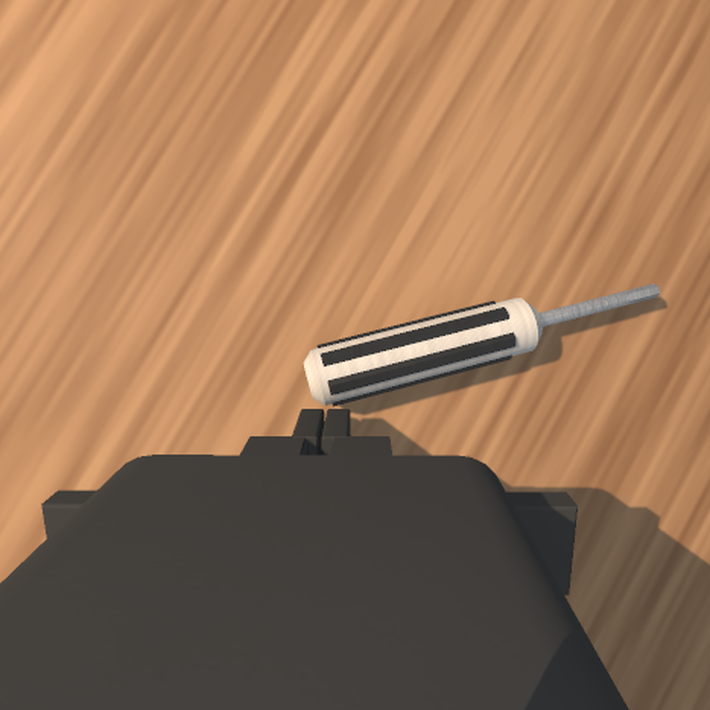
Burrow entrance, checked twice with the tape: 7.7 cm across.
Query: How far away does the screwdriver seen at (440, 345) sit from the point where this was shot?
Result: 13.4 cm.
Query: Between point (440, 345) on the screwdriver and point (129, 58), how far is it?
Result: 12.1 cm.
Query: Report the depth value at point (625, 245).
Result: 15.7 cm.
